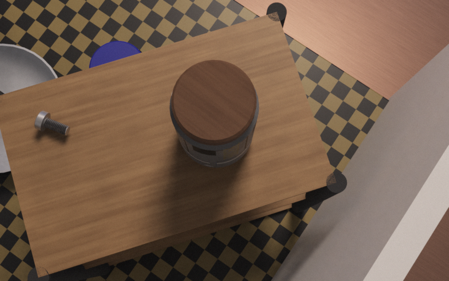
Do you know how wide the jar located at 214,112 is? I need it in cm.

7.1

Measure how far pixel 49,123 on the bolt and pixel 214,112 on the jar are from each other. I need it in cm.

19.7

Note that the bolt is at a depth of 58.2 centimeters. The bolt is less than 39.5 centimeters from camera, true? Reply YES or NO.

NO

